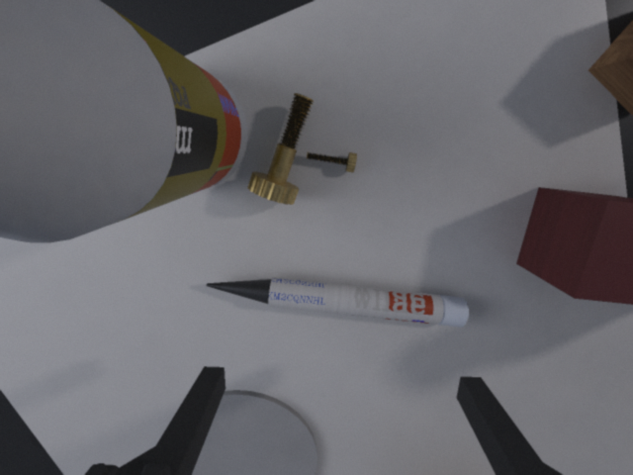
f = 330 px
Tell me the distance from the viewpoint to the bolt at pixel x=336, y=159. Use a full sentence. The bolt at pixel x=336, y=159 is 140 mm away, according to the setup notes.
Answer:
The range from the camera to the bolt at pixel x=336, y=159 is 140 mm.
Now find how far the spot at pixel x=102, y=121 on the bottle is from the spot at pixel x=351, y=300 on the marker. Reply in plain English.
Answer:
Straight-line distance, the spot at pixel x=351, y=300 on the marker to the spot at pixel x=102, y=121 on the bottle: 119 mm.
